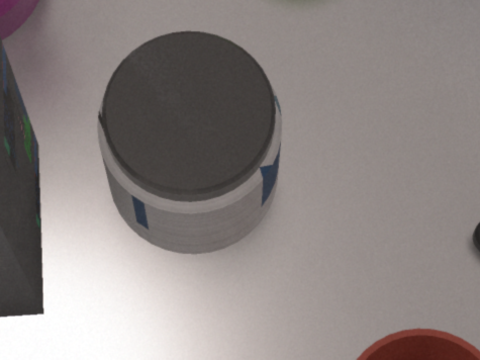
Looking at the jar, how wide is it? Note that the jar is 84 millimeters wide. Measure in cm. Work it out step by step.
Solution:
Actual size ≈ 8.4 cm, as given
No estimate is needed, so the answer is 8.4 cm.
